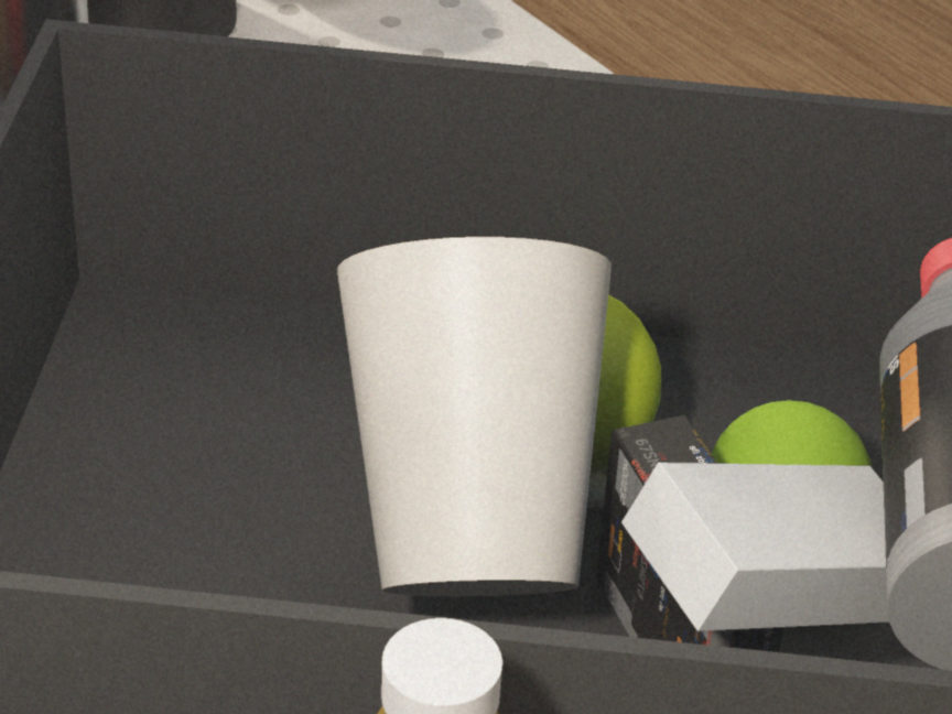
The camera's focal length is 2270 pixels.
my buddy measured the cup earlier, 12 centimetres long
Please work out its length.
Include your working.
Actual size ~ 12.0 cm (given)
No estimate is needed, so the answer is 12.0 cm.
